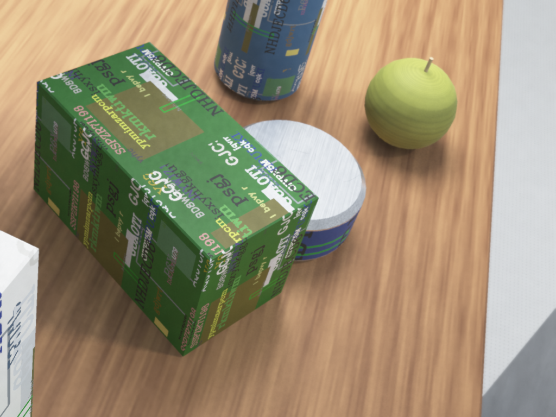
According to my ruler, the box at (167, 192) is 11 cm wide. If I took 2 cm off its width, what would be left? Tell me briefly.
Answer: That comes to 9 cm.
